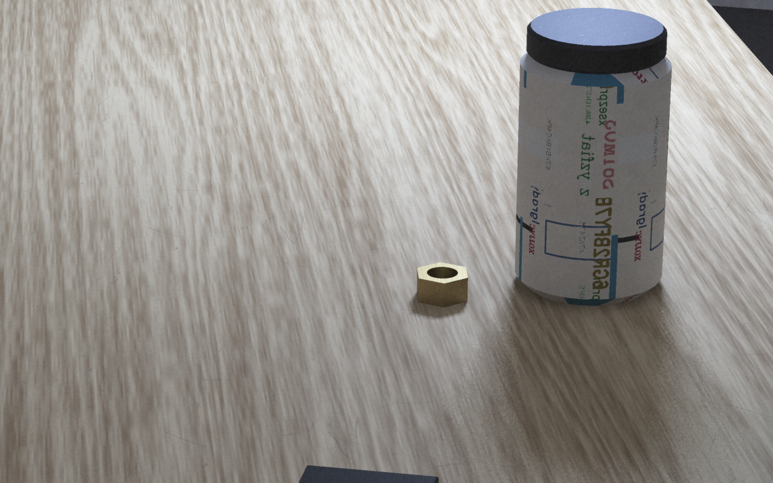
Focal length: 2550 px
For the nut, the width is 0.03 metres.
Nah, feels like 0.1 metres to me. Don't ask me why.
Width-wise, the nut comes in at 0.03 metres.
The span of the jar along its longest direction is 0.16 metres.
